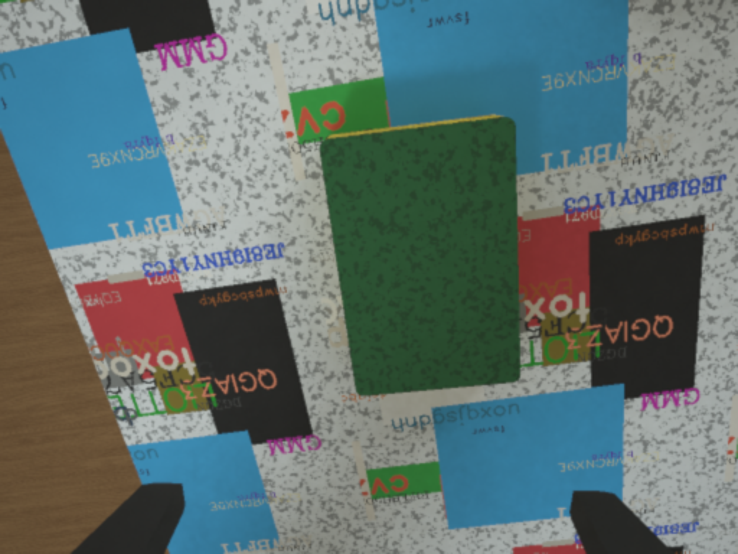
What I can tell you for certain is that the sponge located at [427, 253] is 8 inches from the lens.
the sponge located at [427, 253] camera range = 8 inches.
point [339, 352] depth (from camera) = 9.9 inches.
